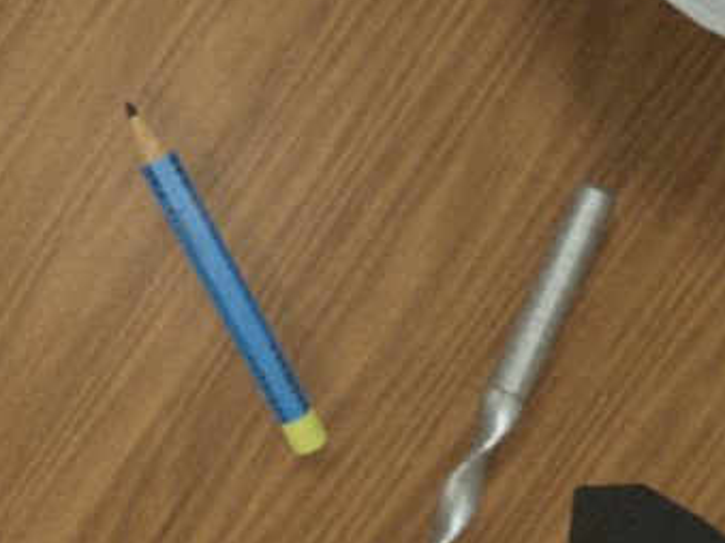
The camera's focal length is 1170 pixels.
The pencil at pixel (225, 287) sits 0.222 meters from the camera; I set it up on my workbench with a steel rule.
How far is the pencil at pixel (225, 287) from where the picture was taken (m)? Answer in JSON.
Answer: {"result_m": 0.222}
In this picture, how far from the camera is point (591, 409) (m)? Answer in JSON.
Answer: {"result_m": 0.253}
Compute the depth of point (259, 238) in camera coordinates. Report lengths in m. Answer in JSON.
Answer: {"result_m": 0.23}
